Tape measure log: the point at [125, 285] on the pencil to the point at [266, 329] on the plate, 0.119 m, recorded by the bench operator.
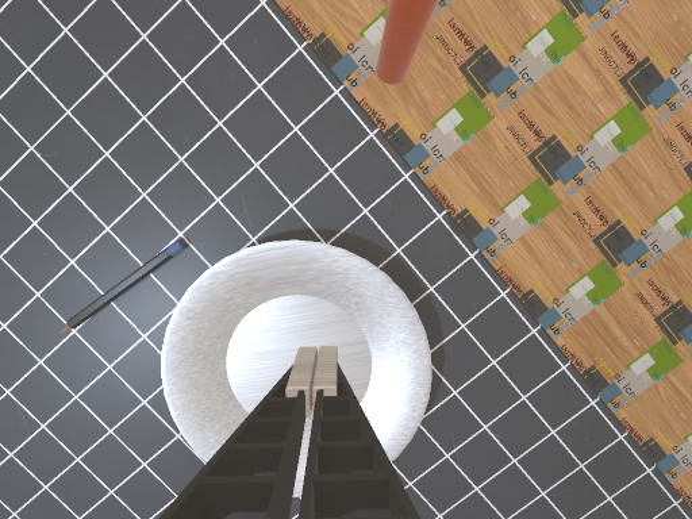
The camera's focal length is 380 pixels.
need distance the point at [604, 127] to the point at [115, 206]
approx. 1.465 m

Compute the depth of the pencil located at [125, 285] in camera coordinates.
approx. 0.308 m

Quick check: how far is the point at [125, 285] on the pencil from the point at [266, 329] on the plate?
0.119 m

